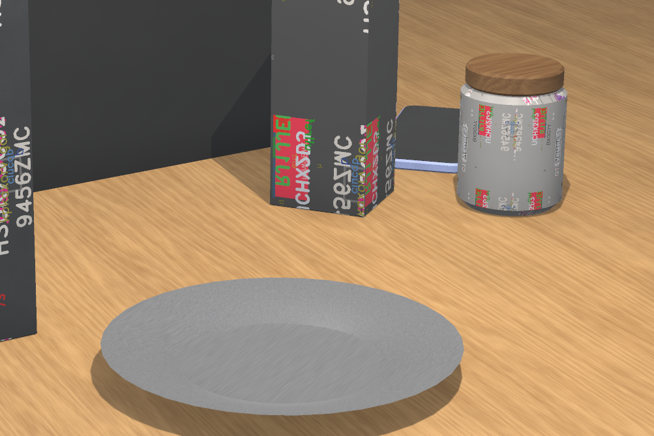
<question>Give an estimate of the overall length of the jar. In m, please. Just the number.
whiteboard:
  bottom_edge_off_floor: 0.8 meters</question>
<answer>0.12</answer>
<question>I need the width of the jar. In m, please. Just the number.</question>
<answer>0.07</answer>
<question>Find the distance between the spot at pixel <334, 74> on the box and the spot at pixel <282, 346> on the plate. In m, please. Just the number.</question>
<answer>0.28</answer>
